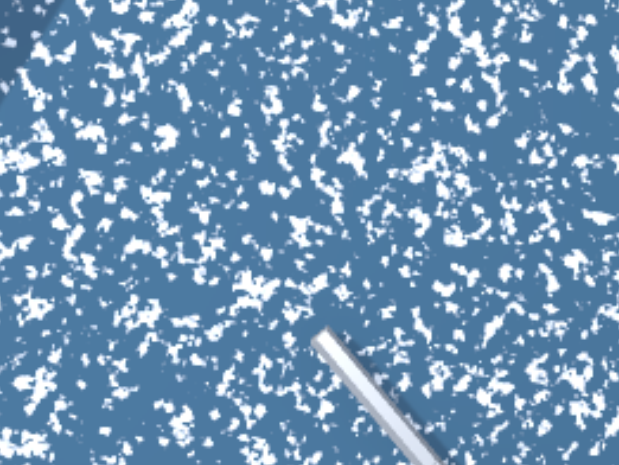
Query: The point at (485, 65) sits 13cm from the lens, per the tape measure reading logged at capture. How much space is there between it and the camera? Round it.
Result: 13cm
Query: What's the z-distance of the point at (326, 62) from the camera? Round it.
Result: 13cm
